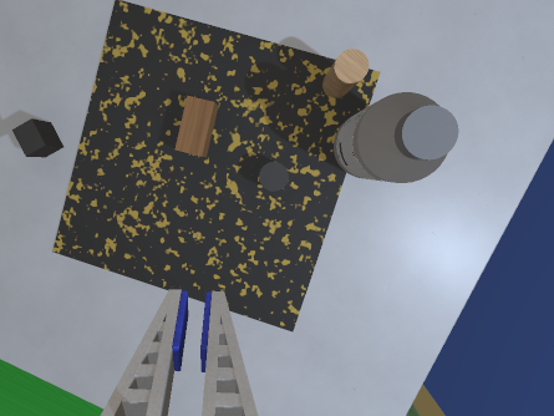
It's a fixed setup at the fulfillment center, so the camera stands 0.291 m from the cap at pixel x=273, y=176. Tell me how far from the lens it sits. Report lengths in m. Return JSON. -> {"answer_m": 0.291}
